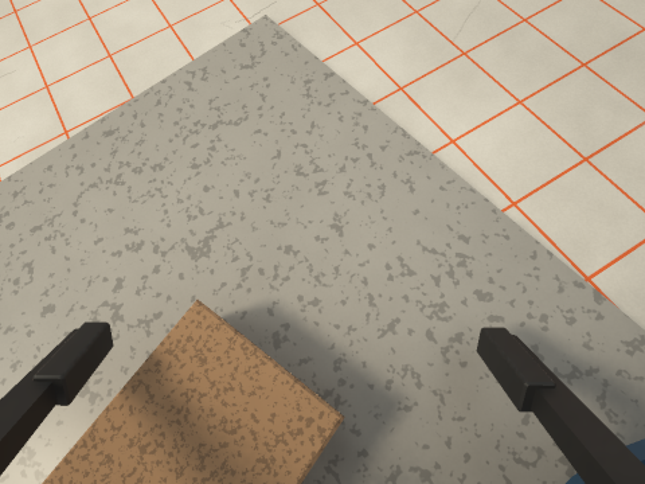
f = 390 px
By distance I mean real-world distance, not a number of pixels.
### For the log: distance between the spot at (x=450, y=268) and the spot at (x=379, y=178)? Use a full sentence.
Measured point to point, the spot at (x=450, y=268) and the spot at (x=379, y=178) are 39 millimeters apart.

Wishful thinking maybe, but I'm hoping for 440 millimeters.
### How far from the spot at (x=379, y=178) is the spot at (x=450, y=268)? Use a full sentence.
The spot at (x=450, y=268) and the spot at (x=379, y=178) are 39 millimeters apart.

